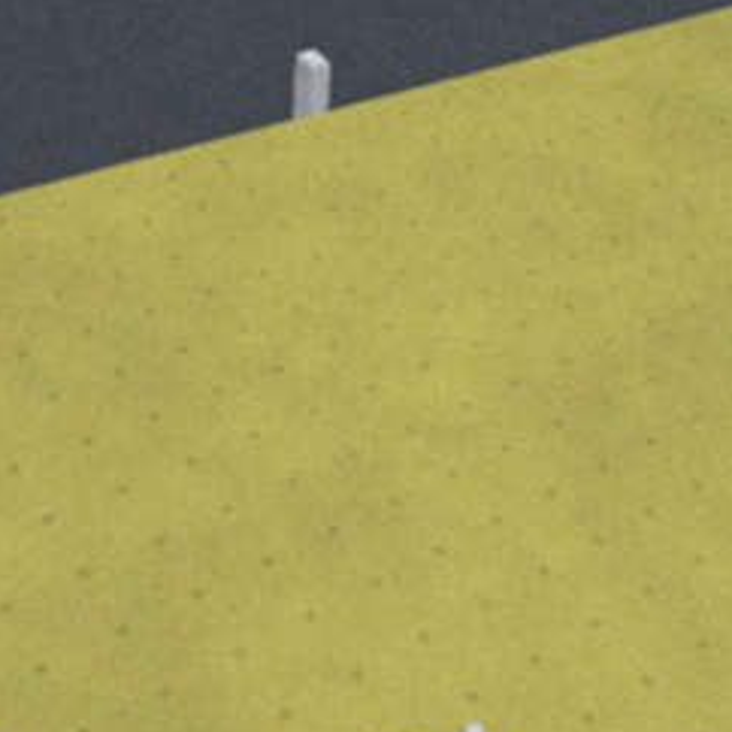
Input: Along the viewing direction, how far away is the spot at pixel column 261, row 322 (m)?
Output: About 0.346 meters.
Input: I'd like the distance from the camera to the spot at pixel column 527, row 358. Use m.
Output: About 0.345 meters.
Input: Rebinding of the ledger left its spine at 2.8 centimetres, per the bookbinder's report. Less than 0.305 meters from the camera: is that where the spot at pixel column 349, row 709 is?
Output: Yes.
